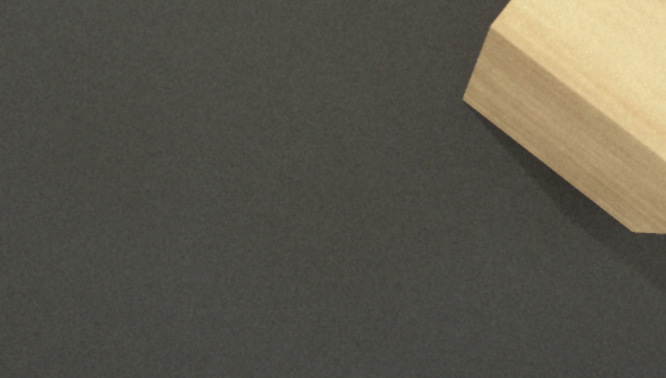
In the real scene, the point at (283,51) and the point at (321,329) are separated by 72 mm, point to point.
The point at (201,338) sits 143 mm from the camera.
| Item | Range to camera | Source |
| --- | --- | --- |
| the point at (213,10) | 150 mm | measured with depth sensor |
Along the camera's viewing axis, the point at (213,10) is 150 mm out.
